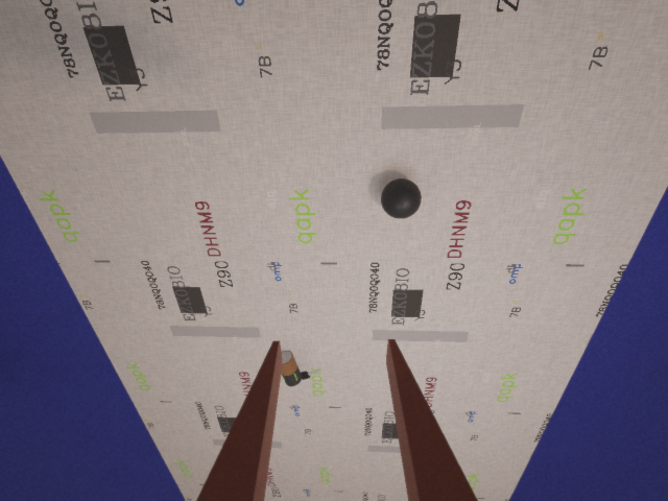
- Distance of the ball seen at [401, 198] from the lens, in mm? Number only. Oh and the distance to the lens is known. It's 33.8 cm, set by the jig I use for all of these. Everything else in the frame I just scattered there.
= 338
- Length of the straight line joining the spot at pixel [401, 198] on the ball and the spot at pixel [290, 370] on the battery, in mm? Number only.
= 302
